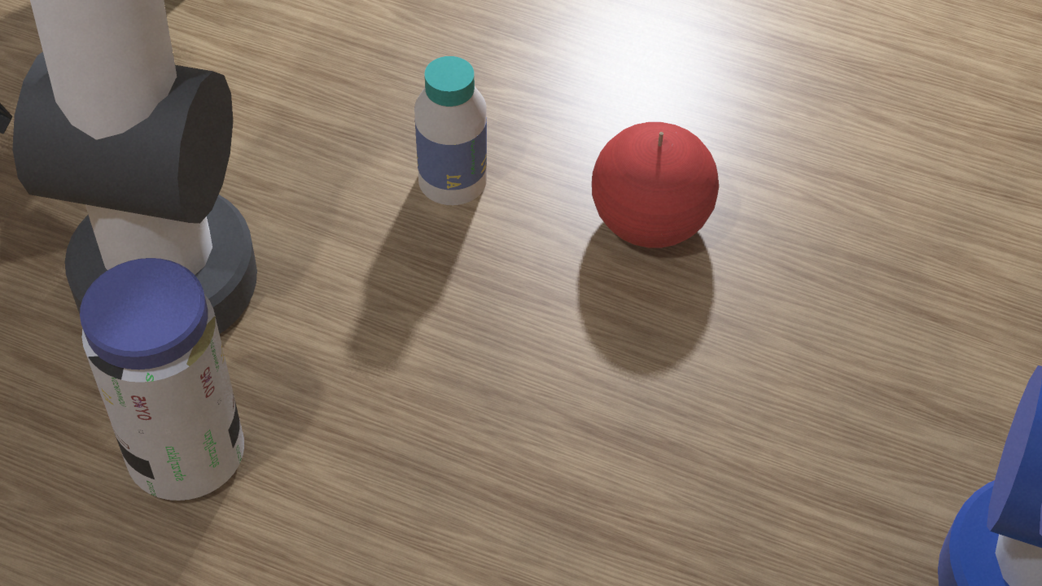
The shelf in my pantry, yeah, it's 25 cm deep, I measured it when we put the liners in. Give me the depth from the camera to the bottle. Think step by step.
True span ≈ 4.4 cm
Edges: (415, 130), (486, 130)
Span in pixels = 486 − 415 = 71 px
Focal length ≈ 1570 px
Distance from the camera = focal length × true span ÷ span in pixels = 1570 × 4.4 ÷ 71 = 97.3 cm
